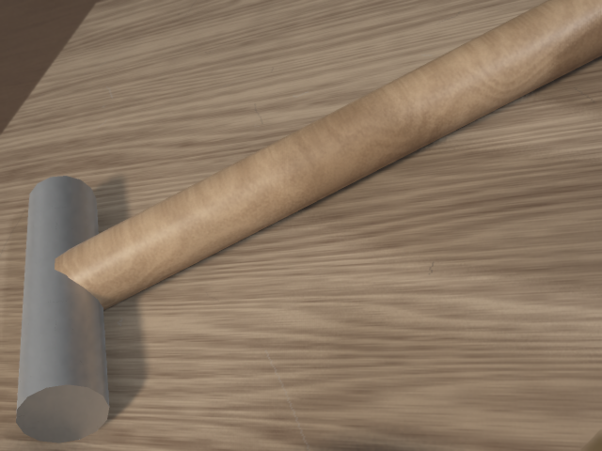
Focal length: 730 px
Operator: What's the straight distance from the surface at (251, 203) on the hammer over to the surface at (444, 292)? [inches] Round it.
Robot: 3 inches.
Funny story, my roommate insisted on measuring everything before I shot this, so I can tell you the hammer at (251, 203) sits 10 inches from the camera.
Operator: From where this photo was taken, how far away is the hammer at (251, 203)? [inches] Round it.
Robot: 10 inches.
